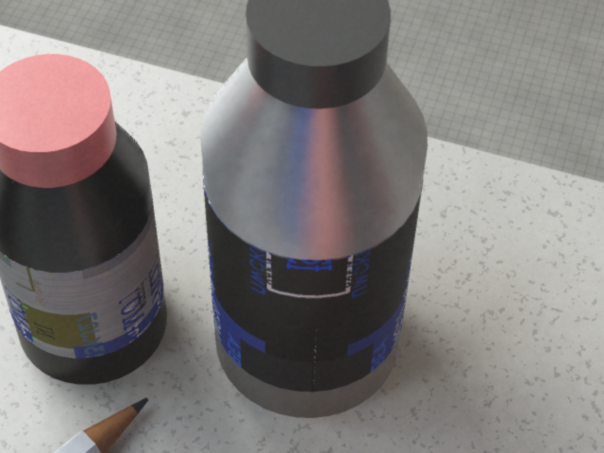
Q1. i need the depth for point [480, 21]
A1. 135.1 cm

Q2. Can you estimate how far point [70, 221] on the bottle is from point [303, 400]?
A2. 8.5 cm

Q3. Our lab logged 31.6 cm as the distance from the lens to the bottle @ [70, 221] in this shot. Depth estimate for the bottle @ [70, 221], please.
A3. 31.6 cm

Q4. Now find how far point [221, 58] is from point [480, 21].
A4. 27.3 cm

